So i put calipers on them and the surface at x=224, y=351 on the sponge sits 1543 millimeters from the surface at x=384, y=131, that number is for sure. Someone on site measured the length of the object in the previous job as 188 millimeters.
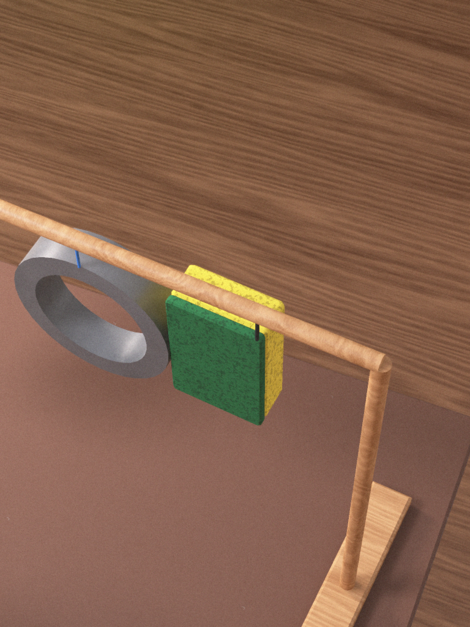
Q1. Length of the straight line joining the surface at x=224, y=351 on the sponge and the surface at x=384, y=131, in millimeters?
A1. 1543 millimeters

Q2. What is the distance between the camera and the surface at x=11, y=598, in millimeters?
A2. About 910 millimeters

